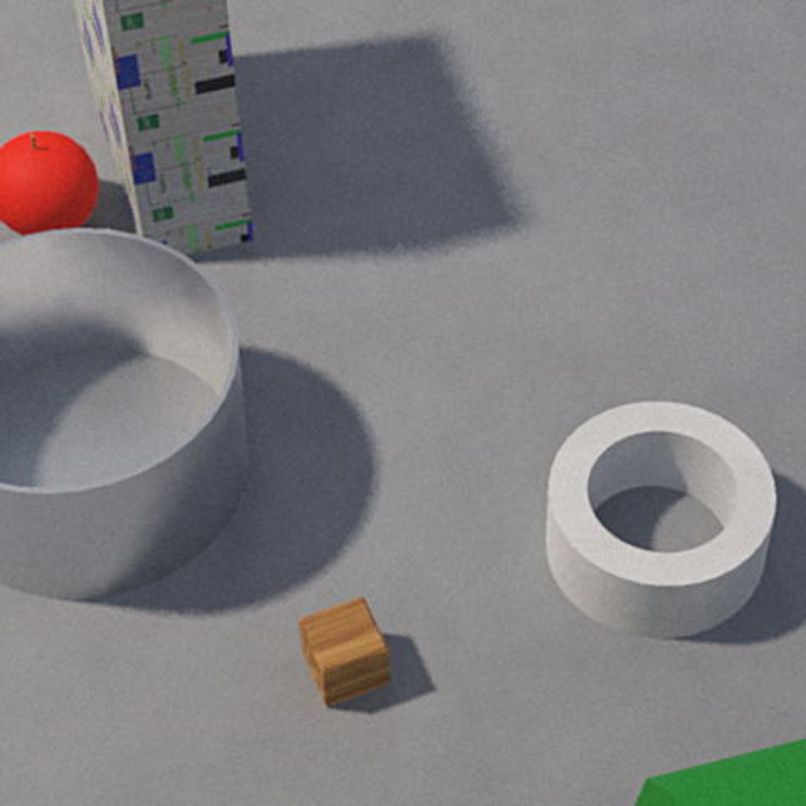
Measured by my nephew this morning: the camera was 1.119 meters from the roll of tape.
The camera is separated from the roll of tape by 1.119 meters.
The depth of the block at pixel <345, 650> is 1.029 meters.
